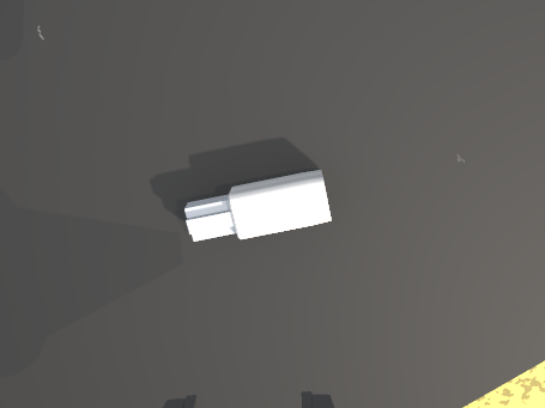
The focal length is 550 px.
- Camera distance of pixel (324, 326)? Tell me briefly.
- It's roughly 20.2 centimetres from the lens.
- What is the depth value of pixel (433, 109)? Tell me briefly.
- The camera is 17.7 centimetres from pixel (433, 109).
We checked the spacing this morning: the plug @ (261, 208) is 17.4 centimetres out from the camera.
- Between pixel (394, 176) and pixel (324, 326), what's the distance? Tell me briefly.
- 6.1 centimetres
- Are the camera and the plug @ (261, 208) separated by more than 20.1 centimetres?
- No
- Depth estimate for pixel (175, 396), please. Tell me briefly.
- The camera is 21.2 centimetres from pixel (175, 396).
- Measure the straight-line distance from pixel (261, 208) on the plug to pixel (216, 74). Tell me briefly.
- 4.4 centimetres
